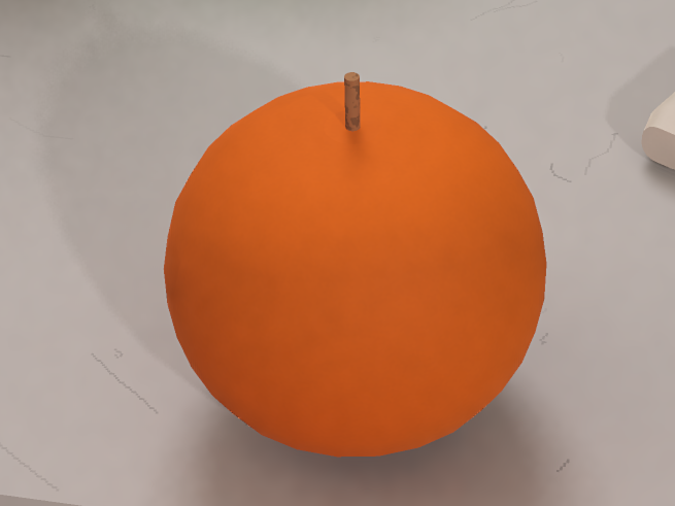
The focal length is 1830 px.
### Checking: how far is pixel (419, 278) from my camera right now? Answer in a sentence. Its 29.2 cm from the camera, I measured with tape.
That's 29.2 cm.

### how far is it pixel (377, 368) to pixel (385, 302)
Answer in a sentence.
I get 1.1 cm.

